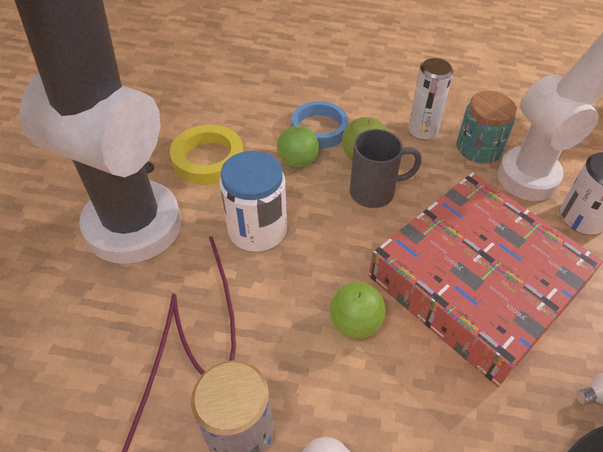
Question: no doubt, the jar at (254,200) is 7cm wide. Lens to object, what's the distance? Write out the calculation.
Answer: Real span = 7.0 cm (as stated)
Opposite edges: (222, 202), (285, 199)
Span in the image = √((285 - 222)² + (202 - 199)²) = 63 px
Focal length ≈ 540 px
Distance from the camera = focal length · real span / span in the image = 540 · 7.0 / 63 = 60.0 cm
